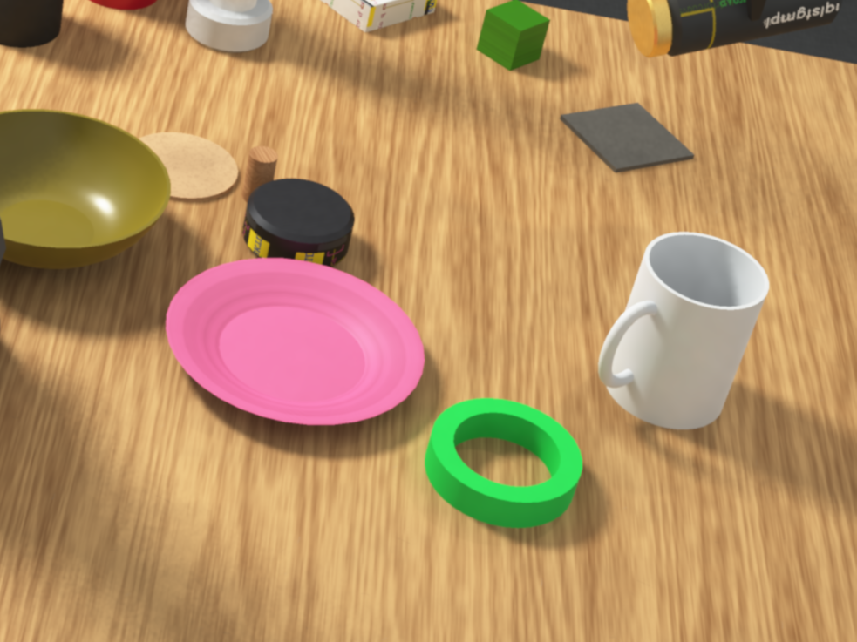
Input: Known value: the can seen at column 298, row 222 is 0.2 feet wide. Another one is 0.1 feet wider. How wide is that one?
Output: 0.3 feet.
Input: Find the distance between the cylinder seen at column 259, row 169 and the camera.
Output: 3.8 feet.
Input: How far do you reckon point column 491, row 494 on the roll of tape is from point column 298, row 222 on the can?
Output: 0.7 feet.
